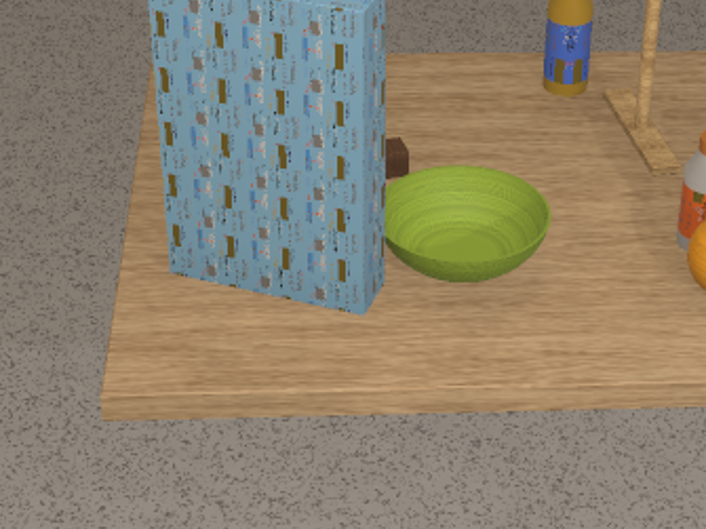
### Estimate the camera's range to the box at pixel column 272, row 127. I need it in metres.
It's about 1.49 m away.

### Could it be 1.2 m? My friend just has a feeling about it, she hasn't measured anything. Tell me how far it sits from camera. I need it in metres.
Its depth is about 1.49 m.

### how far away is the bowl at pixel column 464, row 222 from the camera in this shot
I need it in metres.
Estimated at 1.67 m.

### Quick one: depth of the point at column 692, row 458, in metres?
Roughly 2.62 m.

